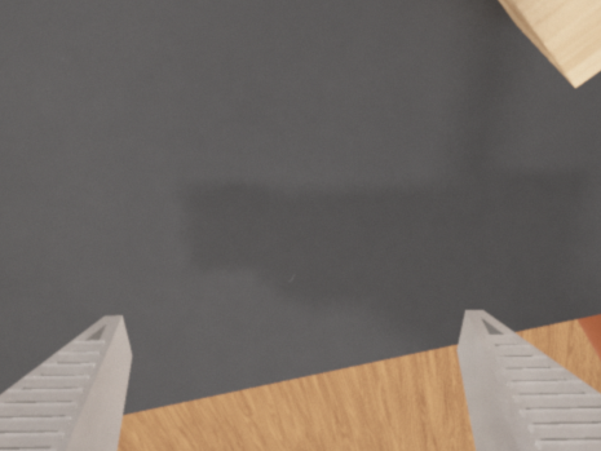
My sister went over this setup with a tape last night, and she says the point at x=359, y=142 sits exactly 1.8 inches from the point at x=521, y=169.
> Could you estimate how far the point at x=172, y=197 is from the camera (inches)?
6.5 inches.
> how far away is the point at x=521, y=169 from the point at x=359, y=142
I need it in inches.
1.8 inches.
